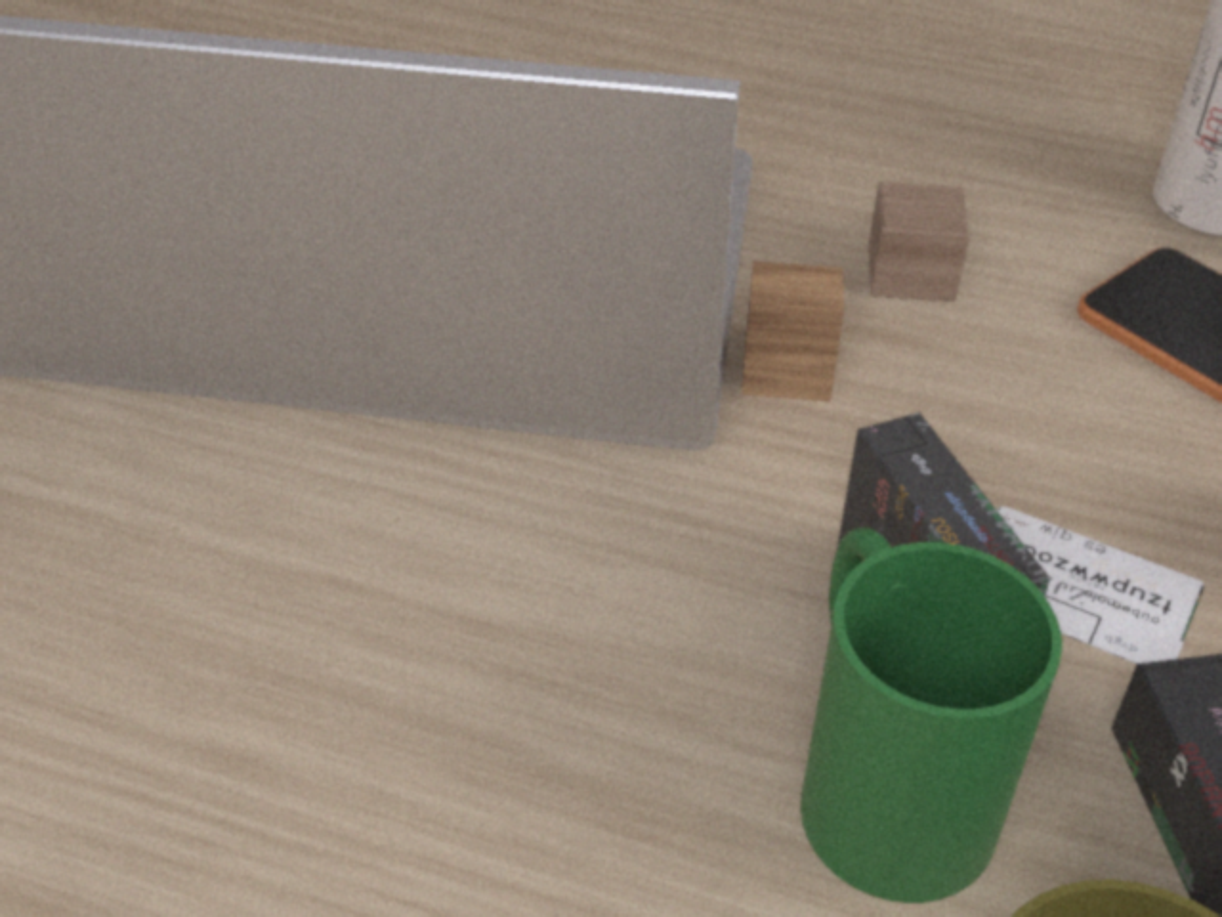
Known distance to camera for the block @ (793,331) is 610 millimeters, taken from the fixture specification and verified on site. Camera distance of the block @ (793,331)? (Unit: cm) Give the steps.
Depth ≈ 61.0 cm (your figure)
Answer: 61.0 cm
